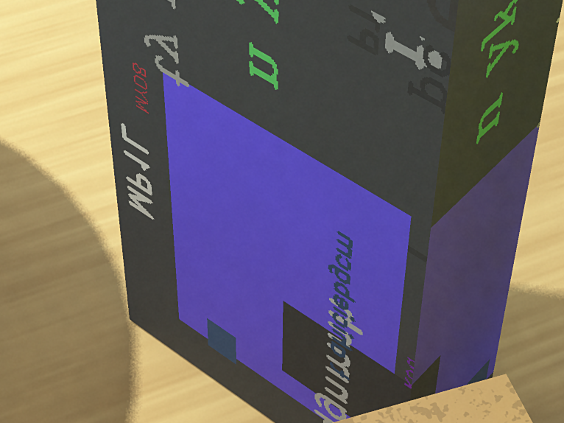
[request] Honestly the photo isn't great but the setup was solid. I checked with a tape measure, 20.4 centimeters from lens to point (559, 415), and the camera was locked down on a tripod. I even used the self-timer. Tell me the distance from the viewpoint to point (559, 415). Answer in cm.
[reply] 20.4 centimeters
